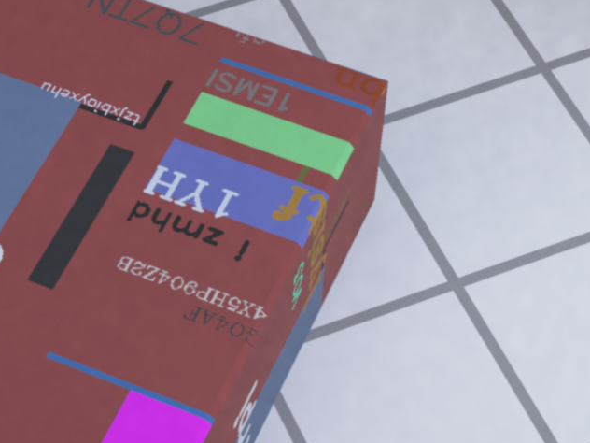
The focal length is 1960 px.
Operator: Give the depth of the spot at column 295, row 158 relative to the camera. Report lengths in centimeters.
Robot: 25.1 cm.
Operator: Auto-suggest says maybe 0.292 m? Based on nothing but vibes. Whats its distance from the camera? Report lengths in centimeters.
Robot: 25.1 cm.
